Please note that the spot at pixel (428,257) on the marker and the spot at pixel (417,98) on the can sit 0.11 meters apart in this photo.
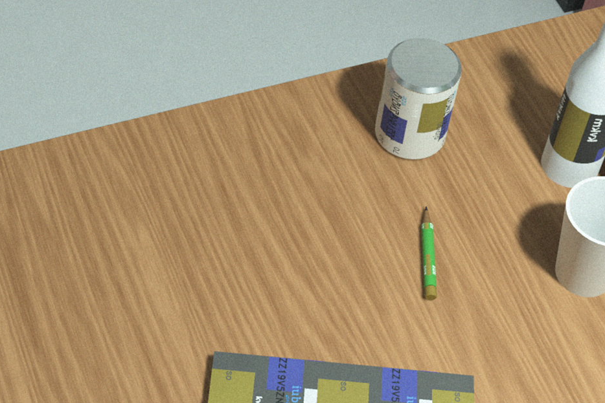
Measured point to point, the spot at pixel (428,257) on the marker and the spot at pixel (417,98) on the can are 0.11 meters apart.
